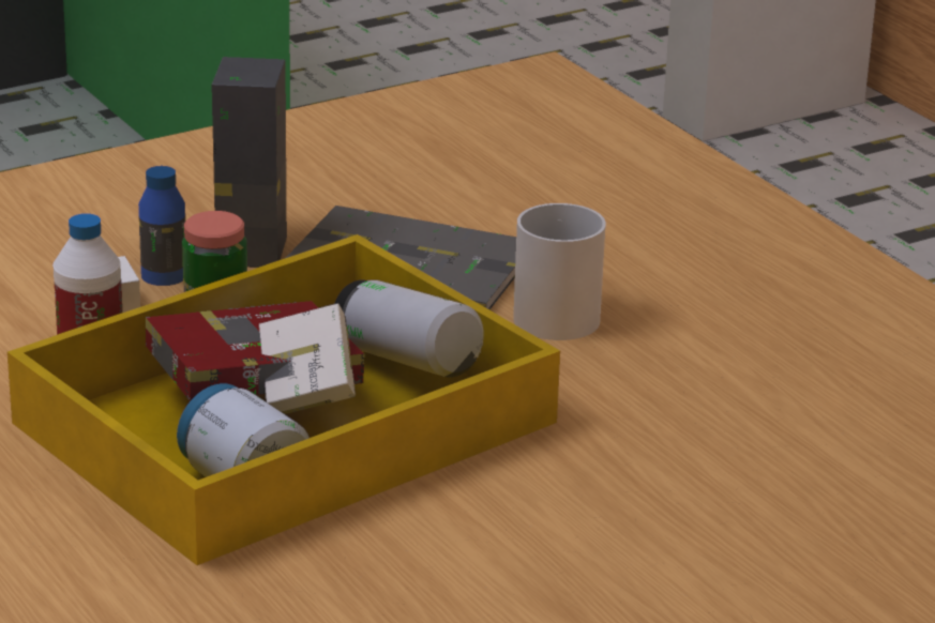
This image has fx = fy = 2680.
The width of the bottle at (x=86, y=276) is 0.2 ft.
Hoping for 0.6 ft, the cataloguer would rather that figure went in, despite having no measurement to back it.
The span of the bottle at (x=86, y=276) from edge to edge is 0.2 ft.
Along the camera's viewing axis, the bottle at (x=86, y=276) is 8.2 ft out.
